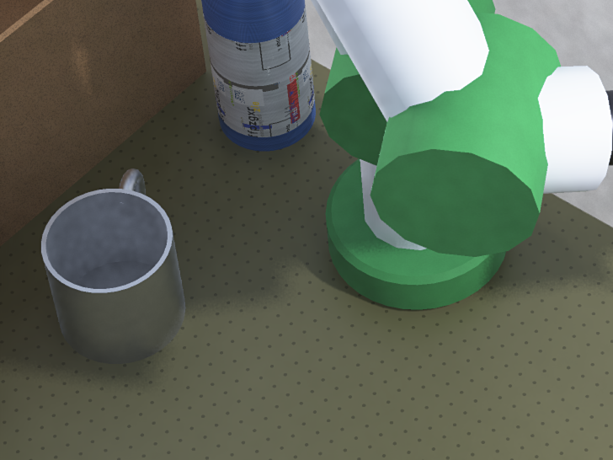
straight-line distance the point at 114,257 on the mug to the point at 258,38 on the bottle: 17 cm
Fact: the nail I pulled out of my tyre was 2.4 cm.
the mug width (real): 8 cm
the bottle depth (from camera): 157 cm
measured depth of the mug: 159 cm
